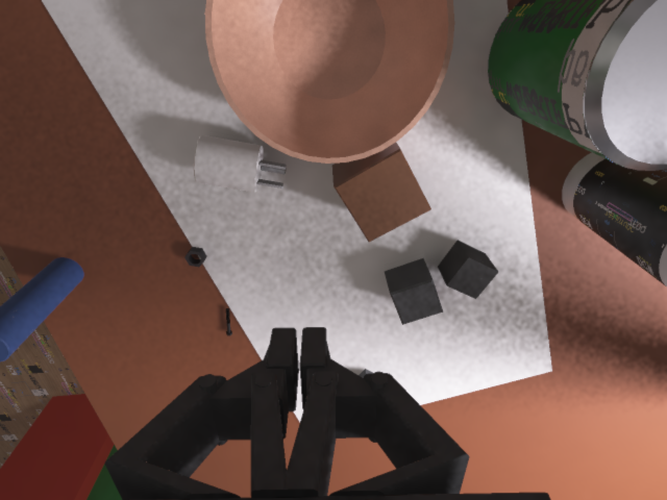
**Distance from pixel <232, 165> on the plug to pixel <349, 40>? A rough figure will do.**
10 centimetres

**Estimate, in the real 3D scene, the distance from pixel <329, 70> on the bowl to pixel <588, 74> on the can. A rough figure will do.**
14 centimetres

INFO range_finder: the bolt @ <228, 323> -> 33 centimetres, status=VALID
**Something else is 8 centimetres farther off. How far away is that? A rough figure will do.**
41 centimetres

